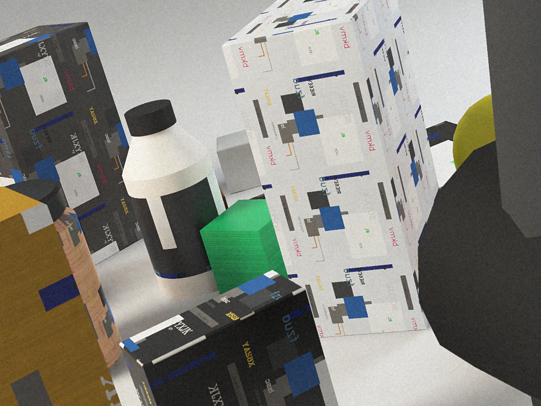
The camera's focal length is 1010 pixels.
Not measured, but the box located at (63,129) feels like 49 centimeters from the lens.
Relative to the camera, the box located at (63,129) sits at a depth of 70.9 centimeters.
